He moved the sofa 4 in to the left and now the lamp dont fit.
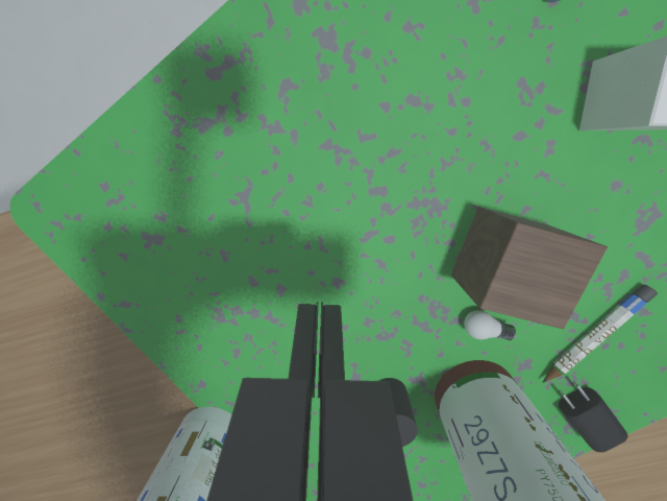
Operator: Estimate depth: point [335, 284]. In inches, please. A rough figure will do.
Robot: 10
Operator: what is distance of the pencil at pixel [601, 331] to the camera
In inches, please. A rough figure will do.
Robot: 10
